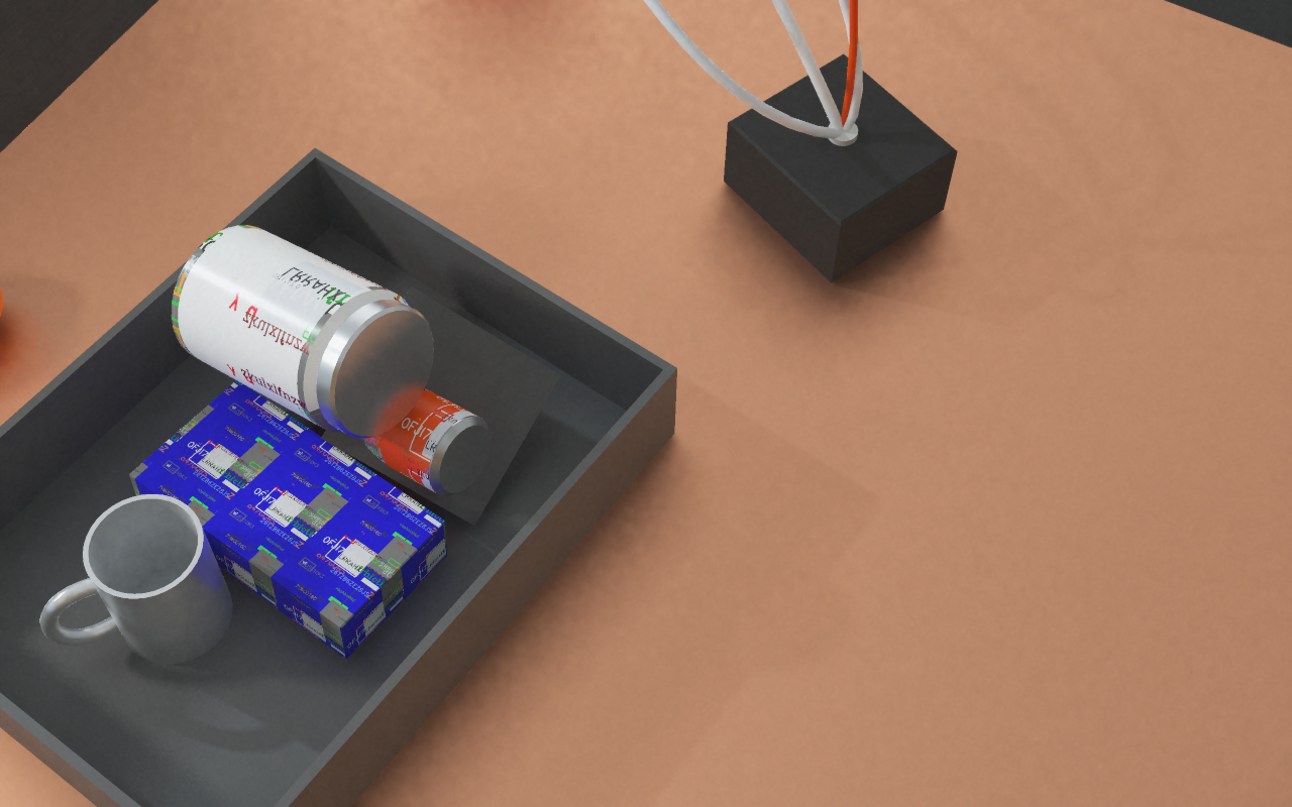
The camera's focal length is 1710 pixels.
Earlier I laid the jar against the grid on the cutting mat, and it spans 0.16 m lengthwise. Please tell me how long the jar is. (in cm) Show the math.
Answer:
True span ≈ 16.0 cm (as stated)
There's nothing to calculate: the length is 16.0 cm.
